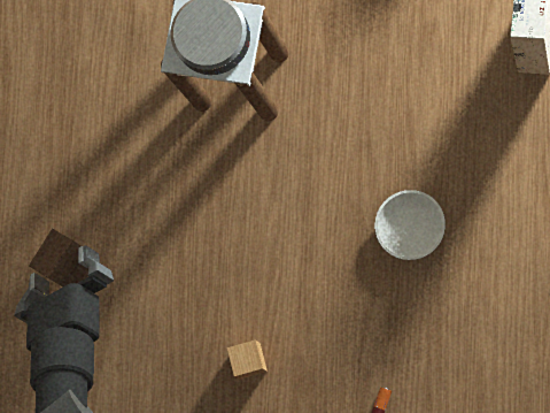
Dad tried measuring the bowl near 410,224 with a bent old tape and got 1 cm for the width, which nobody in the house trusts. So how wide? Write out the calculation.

Depth ≈ 263.1 cm
Edge pixels: (376, 224), (444, 224)
Size in pixels = 444 − 376 = 68 px
Focal length ≈ 2260 px
Real size = depth × size in pixels / focal length = 263.1 × 68 / 2260 = 7.9 cm
